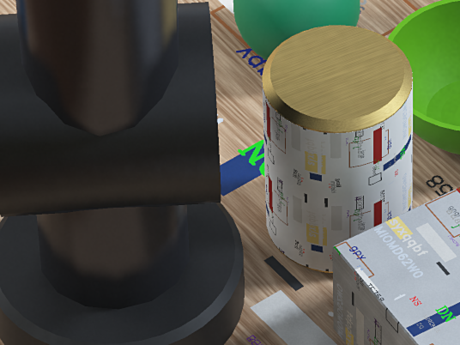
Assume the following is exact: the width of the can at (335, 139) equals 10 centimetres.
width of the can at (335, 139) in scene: 10 centimetres
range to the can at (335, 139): 276 centimetres
